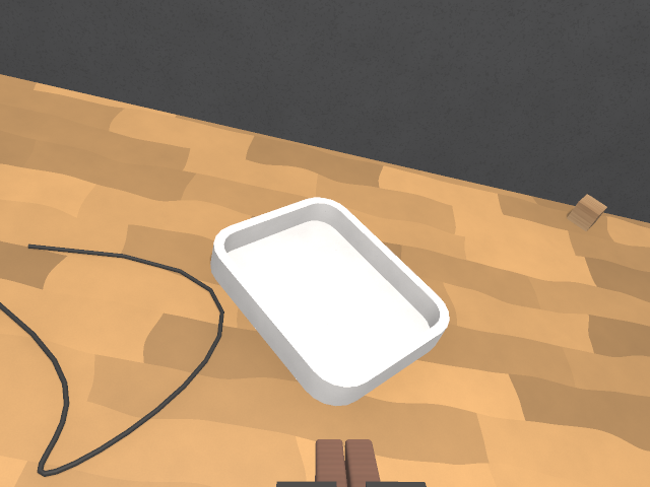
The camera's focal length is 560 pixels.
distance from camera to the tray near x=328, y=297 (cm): 43.5
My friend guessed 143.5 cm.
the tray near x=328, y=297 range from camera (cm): 43.5
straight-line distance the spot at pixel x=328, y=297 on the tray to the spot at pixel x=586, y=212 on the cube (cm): 31.8
